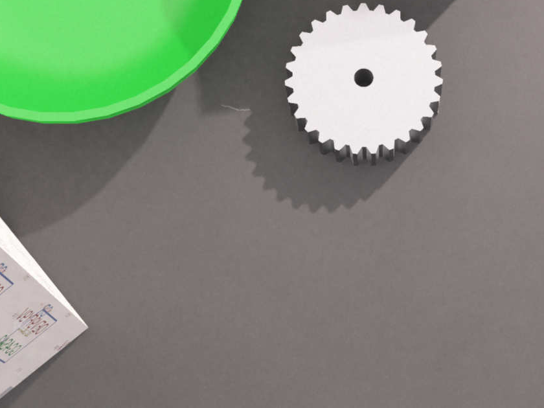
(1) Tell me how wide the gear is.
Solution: Maybe 5cm.
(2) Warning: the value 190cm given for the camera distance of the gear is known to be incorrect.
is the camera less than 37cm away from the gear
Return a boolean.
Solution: false
